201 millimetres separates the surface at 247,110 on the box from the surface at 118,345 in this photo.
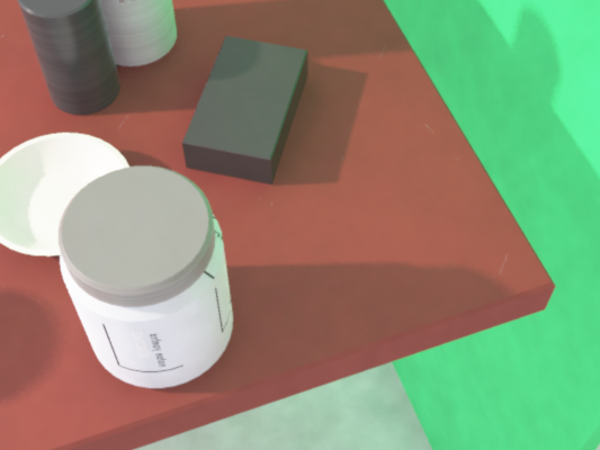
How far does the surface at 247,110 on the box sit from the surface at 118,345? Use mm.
201 millimetres
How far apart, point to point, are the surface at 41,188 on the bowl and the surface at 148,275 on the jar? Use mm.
Roughly 196 millimetres
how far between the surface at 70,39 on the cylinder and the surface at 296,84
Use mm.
Roughly 153 millimetres
